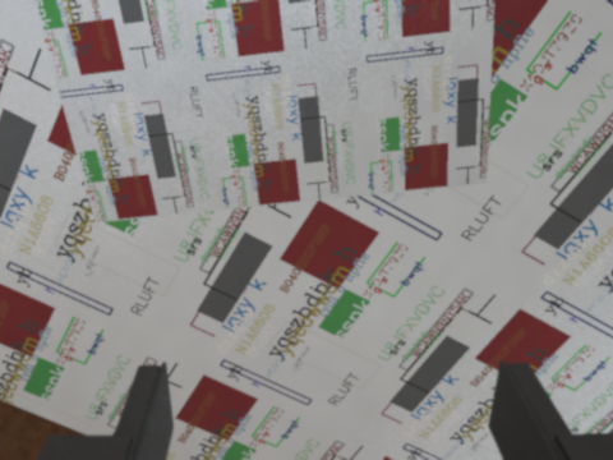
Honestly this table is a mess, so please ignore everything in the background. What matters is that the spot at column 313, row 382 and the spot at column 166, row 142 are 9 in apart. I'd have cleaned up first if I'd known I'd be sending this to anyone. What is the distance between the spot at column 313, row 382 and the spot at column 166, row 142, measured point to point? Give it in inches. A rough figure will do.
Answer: From what you told me, 9 in.
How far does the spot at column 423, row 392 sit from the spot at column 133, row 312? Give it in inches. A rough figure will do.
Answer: I get 10 in.
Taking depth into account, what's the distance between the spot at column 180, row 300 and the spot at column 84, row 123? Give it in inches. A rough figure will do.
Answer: I get 6 in.
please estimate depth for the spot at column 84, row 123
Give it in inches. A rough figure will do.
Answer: The depth is 14 in.
